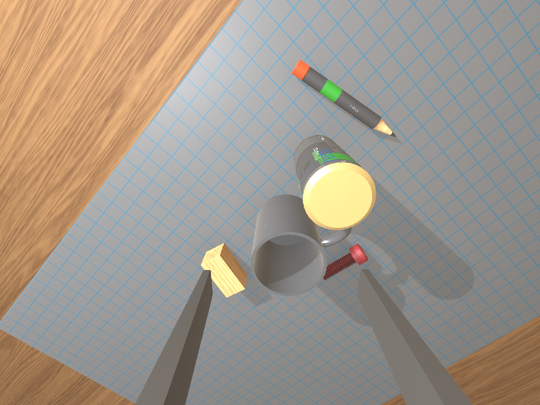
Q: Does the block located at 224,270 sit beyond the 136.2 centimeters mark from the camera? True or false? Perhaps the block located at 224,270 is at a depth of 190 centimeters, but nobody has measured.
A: False
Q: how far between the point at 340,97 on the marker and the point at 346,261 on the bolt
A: approx 19.8 centimeters
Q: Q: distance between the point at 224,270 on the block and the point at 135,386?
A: roughly 32.6 centimeters
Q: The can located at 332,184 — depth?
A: Close to 19.5 centimeters.
